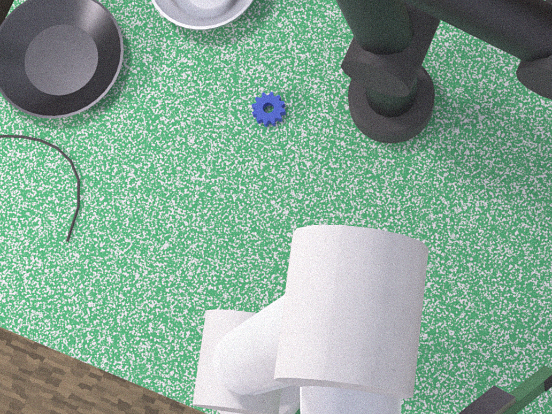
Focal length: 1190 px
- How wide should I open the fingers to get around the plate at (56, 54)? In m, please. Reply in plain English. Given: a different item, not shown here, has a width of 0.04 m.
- Something like 0.15 m.
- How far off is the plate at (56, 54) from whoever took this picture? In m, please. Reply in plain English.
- Maybe 1.34 m.
